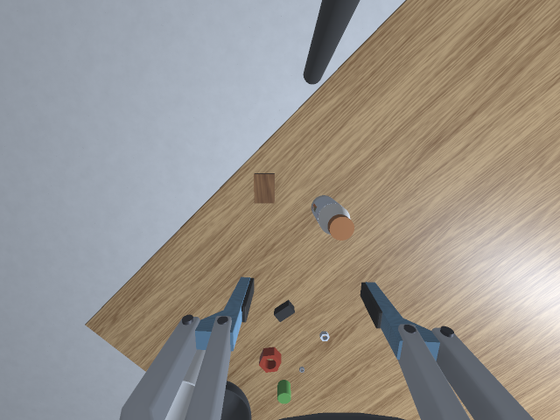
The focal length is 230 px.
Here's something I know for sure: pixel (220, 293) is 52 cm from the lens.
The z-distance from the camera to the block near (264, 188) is 44.7 cm.
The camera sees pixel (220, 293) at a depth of 52 cm.
